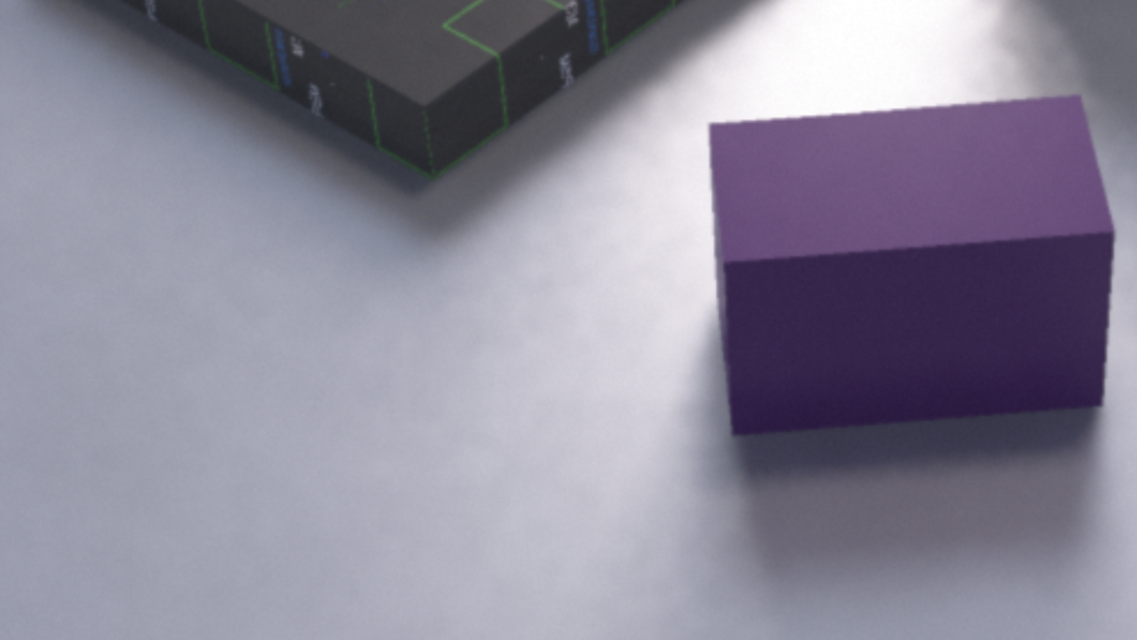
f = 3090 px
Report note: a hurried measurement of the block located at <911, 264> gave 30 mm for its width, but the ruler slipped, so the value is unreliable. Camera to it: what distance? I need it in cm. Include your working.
Real size ≈ 9.0 cm
Endpoints: (718, 279), (1112, 249)
Apparent size = √((1112 - 718)² + (279 - 249)²) = 395 px
Distance = focal length × real size / apparent size = 3090 × 9.0 / 395 = 70.4 cm
